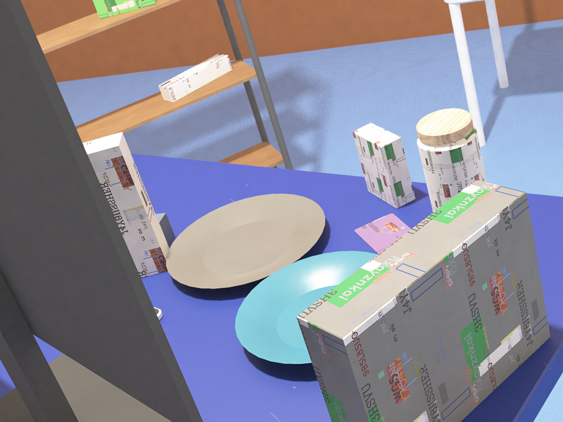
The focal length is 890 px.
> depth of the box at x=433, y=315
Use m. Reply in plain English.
Measured from the camera, the box at x=433, y=315 is 0.722 m away.
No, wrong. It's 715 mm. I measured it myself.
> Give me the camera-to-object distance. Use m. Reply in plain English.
The range from the camera to the box at x=433, y=315 is 0.715 m.
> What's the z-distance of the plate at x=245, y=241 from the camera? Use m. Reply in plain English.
Along the camera's viewing axis, the plate at x=245, y=241 is 1.135 m out.
